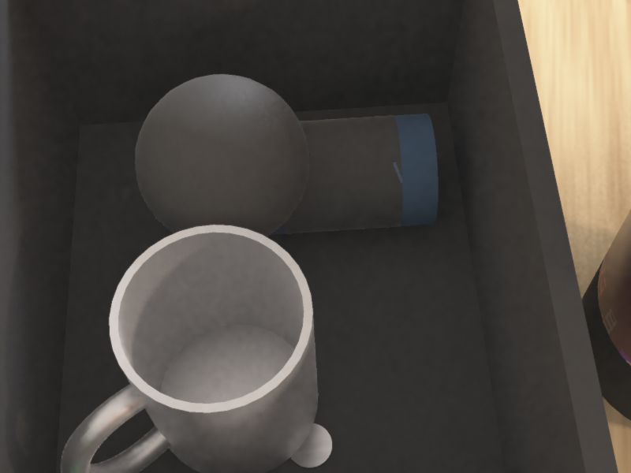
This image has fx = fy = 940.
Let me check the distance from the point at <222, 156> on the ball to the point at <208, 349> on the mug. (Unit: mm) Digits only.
106
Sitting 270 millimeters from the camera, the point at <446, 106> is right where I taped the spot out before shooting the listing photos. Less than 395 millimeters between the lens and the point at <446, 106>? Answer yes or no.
Yes
